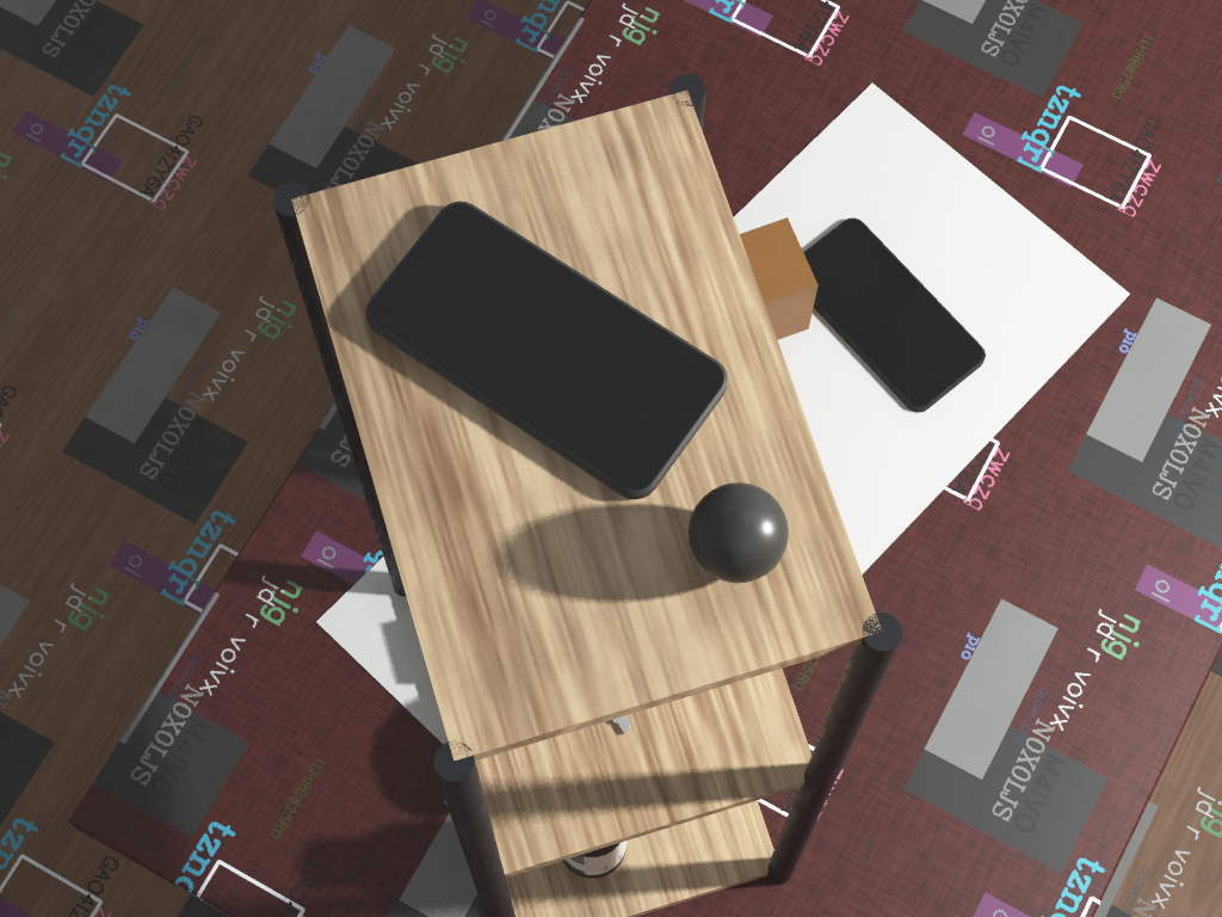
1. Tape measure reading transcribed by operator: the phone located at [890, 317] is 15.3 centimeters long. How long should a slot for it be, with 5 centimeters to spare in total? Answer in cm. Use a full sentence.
That comes to 20.3 centimeters.
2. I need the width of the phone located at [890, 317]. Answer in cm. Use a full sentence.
In reality, the phone located at [890, 317] is 7.4 centimeters wide.
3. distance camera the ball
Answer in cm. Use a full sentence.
The depth of the ball is 95.6 centimeters.
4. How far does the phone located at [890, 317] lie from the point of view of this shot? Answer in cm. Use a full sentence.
The phone located at [890, 317] sits 170.9 centimeters from the camera.
